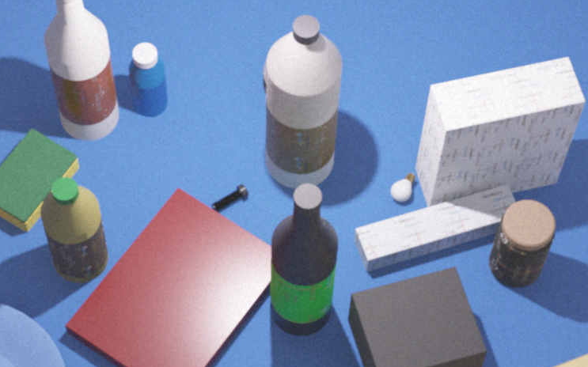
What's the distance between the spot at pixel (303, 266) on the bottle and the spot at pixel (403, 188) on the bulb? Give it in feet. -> About 0.9 ft.
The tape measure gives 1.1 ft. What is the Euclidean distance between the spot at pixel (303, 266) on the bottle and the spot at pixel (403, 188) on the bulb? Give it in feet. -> 1.1 ft
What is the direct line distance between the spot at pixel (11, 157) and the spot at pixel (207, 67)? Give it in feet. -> Straight line: 1.1 ft.
